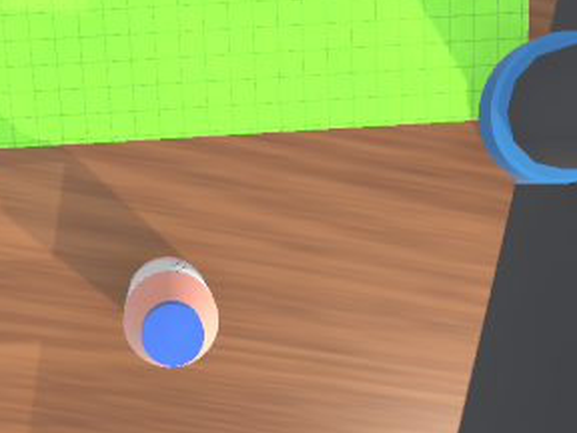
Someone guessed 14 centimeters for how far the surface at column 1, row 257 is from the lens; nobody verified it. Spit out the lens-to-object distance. 45 centimeters
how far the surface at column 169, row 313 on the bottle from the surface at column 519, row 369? 51.5 centimeters
